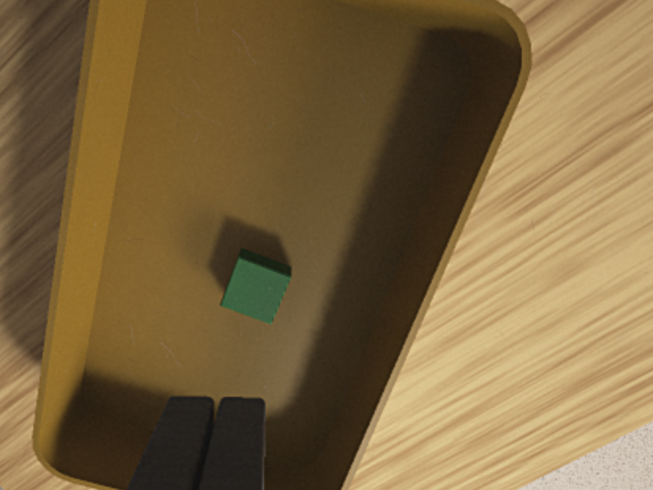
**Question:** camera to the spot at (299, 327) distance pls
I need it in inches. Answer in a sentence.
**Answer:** The depth is 10.9 in.

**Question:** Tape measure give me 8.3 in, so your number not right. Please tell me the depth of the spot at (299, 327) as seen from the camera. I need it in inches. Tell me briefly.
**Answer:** 8.3 in from the camera.

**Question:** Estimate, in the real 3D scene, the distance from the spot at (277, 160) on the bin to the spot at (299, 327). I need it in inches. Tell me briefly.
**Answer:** 2.9 in

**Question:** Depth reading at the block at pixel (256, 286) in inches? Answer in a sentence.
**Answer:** The camera is 7.5 in from the block at pixel (256, 286).

